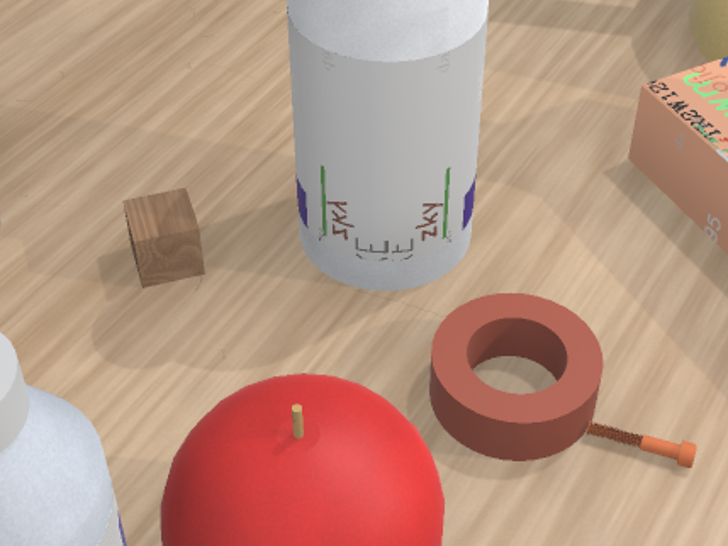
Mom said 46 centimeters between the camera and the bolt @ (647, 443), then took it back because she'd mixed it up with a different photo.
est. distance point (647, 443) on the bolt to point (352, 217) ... 12 centimeters
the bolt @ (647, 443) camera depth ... 38 centimeters
